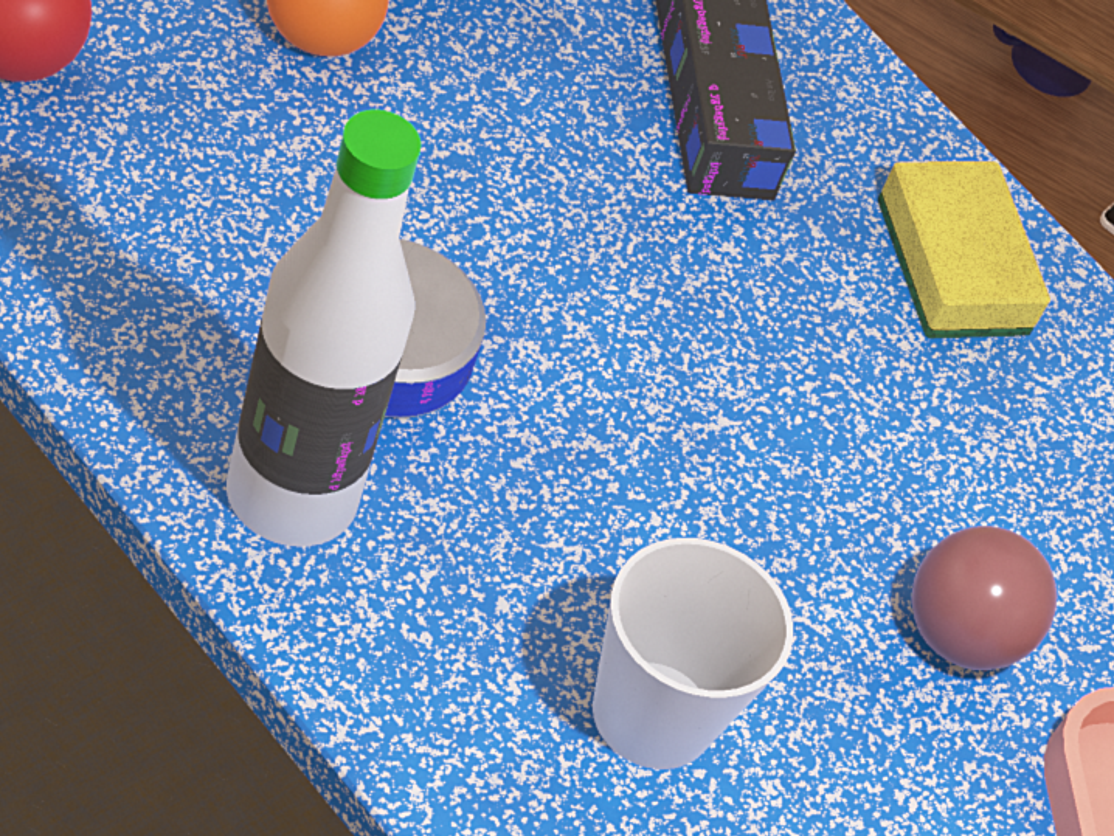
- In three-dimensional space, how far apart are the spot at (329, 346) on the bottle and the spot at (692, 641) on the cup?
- About 22 cm
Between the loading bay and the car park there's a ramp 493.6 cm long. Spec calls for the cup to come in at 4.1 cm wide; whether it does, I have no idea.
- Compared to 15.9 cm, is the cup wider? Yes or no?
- No
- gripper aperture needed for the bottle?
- About 5.8 cm
